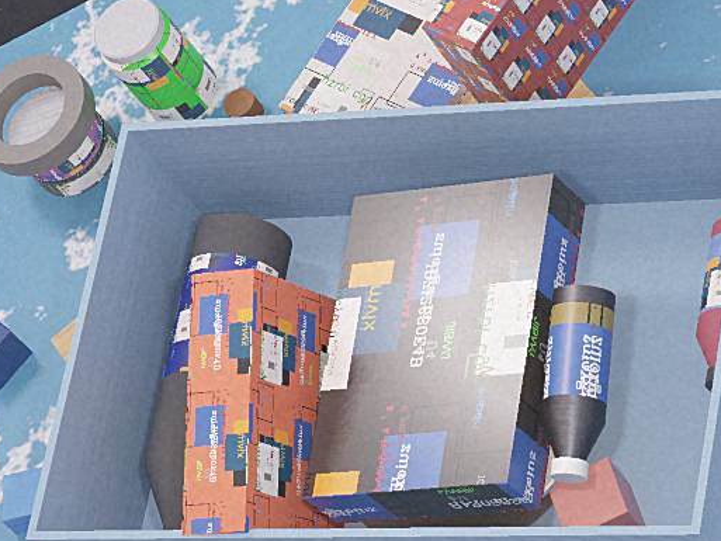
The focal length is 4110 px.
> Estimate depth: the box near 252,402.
3.37 m.
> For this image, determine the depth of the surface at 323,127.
3.53 m.
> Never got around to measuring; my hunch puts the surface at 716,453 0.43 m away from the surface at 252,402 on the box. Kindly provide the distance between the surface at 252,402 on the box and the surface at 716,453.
0.4 m.
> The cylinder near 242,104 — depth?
3.76 m.
